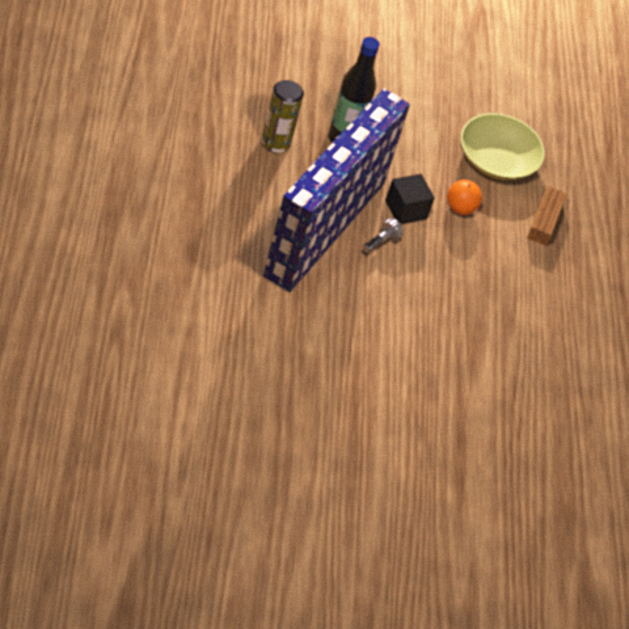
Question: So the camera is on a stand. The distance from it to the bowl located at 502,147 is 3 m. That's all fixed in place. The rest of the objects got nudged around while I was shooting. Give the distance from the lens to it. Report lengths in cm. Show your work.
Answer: Distance from the camera ≈ 300.0 cm (given)
There's nothing to calculate: the depth is 300.0 cm.
